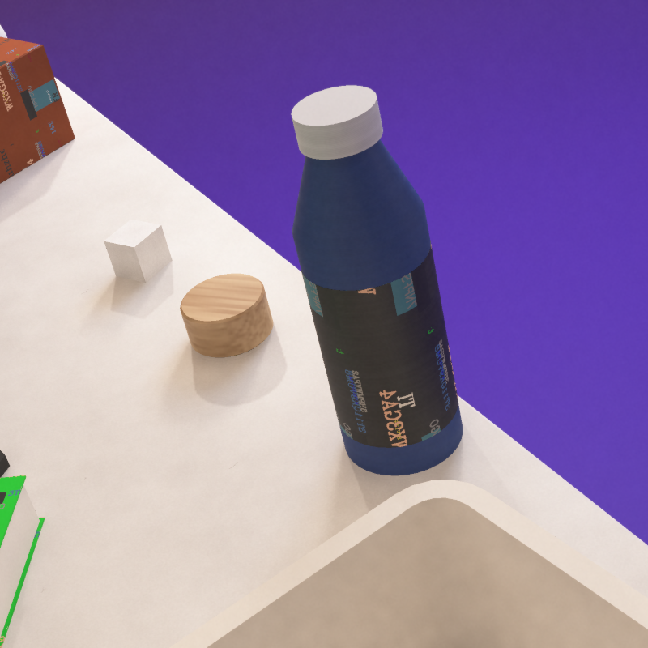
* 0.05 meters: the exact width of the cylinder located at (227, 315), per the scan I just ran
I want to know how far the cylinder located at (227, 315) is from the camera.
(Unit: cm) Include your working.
Physical size = 5.0 cm, as given
Edge pixels: (185, 328), (267, 302)
Size in the image = √((267 - 185)² + (328 - 302)²) = 86 px
Focal length ≈ 1200 px
Distance from the camera = focal length · physical size / size in the image = 1200 · 5.0 / 86 = 69.8 cm
